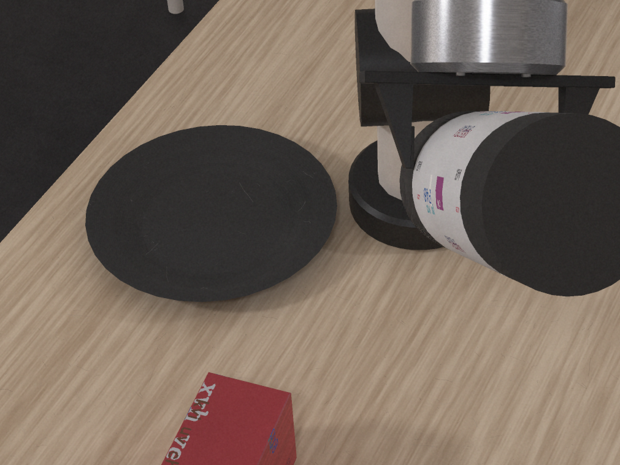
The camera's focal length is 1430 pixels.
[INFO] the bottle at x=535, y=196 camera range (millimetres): 585
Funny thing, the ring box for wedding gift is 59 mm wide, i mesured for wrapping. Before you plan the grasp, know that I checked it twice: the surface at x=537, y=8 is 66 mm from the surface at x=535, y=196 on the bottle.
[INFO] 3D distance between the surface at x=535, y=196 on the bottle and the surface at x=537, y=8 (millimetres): 66
